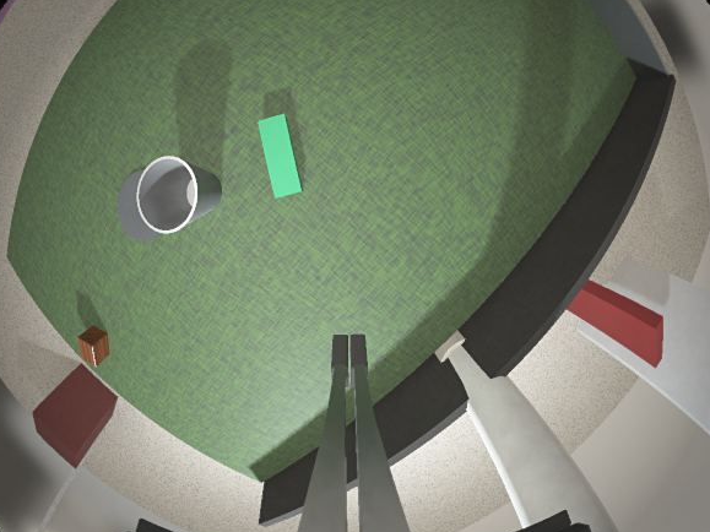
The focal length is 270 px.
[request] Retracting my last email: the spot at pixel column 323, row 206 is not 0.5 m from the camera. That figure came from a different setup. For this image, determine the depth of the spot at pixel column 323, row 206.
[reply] Estimated at 0.345 m.
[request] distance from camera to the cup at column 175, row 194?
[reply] I'd say 0.292 m.
